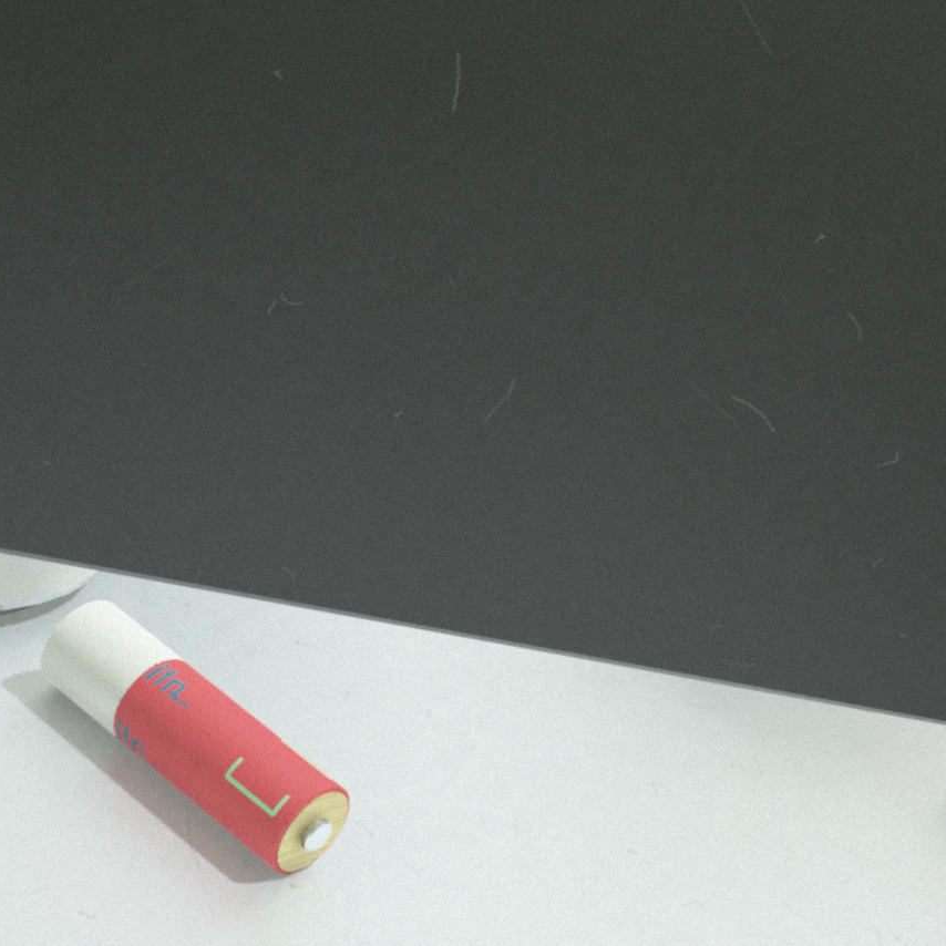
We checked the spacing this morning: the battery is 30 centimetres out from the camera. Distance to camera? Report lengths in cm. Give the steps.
Distance = 30.0 cm (given)
So the depth is 30.0 cm.
